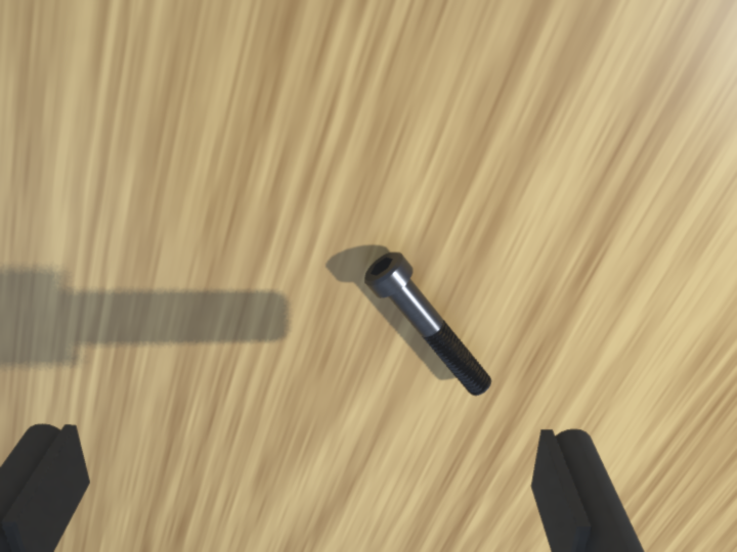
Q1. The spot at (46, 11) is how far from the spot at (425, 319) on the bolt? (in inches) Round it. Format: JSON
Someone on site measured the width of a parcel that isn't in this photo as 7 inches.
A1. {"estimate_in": 4}

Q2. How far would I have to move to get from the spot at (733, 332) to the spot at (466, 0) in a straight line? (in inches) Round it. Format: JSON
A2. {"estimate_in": 5}

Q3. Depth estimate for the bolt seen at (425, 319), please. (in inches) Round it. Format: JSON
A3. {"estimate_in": 7}

